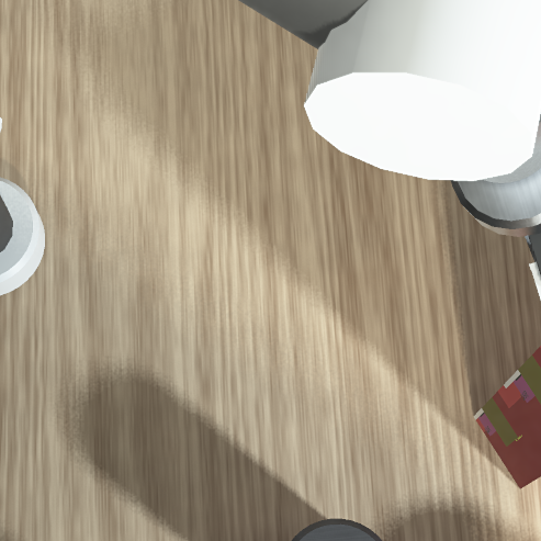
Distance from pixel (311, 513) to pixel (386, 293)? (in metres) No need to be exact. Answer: about 0.18 m
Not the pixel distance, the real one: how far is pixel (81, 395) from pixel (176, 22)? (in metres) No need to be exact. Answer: about 0.32 m
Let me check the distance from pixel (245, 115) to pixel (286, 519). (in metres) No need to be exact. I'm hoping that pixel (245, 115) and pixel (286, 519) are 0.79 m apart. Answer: about 0.32 m
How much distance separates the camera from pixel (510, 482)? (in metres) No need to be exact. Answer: about 0.88 m
